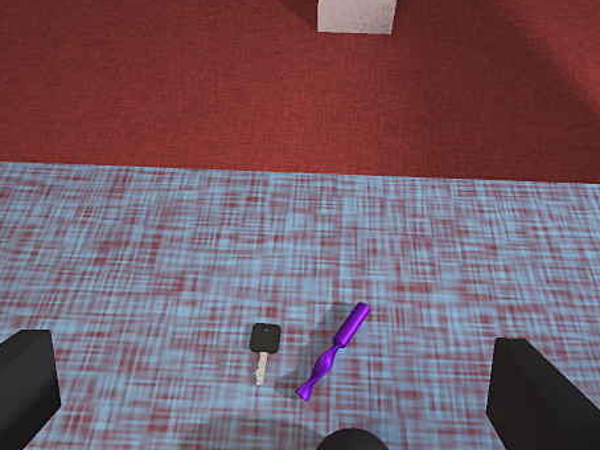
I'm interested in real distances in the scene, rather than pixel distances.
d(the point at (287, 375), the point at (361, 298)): 8.8 cm
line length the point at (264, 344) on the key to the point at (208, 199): 15.8 cm
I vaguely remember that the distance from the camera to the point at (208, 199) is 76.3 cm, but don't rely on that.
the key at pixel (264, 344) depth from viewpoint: 35.6 cm
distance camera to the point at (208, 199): 43.9 cm
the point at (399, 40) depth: 167.5 cm
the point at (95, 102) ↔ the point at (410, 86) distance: 105.3 cm
